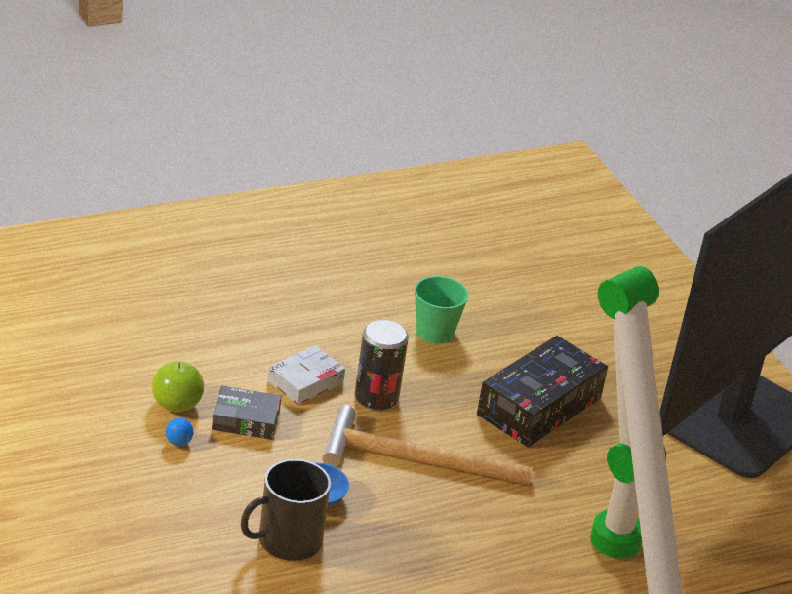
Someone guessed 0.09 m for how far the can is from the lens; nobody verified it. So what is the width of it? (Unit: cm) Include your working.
Distance ≈ 306.4 cm
Opposite edges: (359, 362), (403, 368)
Size in the image = √((403 - 359)² + (368 - 362)²) = 44 px
Focal length ≈ 2130 px
Physical size = distance × size in the image / focal length = 306.4 × 44 / 2130 = 6.3 cm
